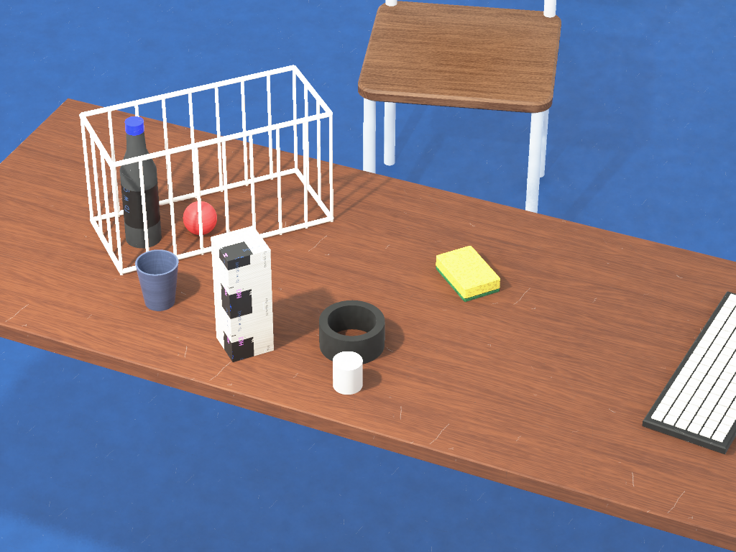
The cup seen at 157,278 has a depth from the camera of 3.08 m.
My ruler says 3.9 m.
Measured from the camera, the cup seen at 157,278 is 3.9 m away.
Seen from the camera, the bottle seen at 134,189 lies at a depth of 4.04 m.
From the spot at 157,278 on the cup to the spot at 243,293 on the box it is 0.24 m.
